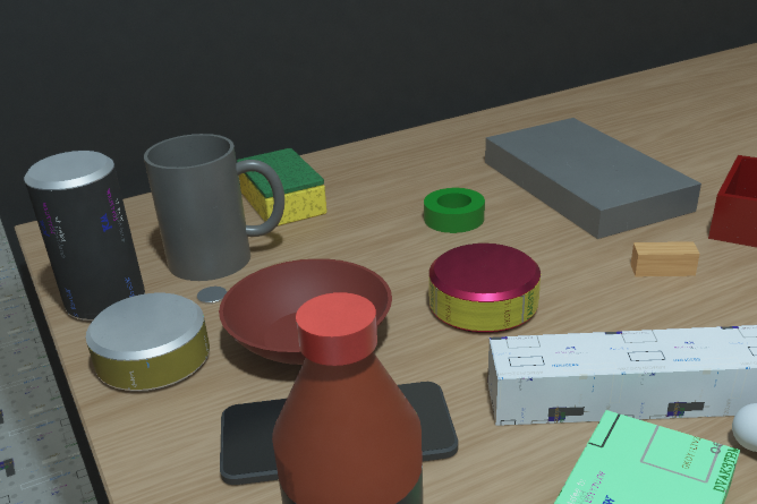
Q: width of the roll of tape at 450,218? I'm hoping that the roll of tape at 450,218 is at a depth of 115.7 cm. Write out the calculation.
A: Depth ≈ 75.7 cm
Edge pixels: (424, 210), (484, 210)
Span in pixels = 484 - 424 = 60 px
Focal length ≈ 830 px
Physical span = depth × span in pixels / focal length = 75.7 × 60 / 830 = 5.5 cm
